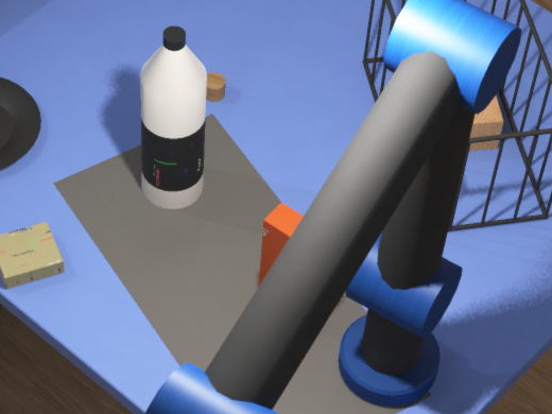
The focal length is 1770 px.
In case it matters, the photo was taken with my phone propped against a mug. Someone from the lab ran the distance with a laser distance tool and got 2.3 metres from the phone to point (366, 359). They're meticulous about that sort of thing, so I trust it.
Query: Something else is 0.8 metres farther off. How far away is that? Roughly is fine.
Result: 3.1 metres
